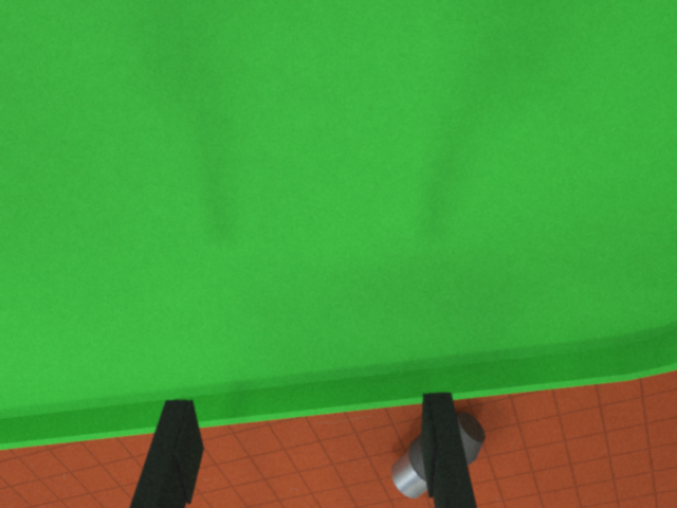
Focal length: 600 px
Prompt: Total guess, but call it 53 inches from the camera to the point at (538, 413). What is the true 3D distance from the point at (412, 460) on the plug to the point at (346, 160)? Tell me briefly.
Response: Around 4.2 inches, point to point.

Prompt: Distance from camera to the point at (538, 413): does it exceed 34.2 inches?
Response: no

